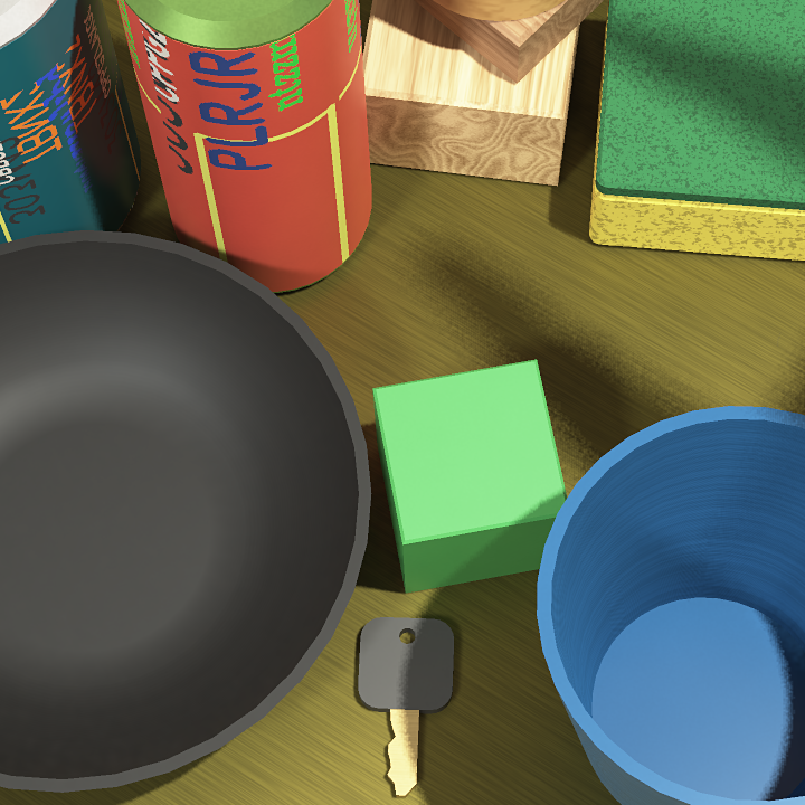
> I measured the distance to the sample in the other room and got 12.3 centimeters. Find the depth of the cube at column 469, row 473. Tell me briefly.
Close to 56.6 centimeters.
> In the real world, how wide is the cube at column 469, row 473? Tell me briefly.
Around 4.1 centimeters, I'd say.
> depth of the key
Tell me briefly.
That's 58.5 centimeters.
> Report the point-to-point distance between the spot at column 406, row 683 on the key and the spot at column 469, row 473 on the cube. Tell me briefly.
Close to 5.7 centimeters.
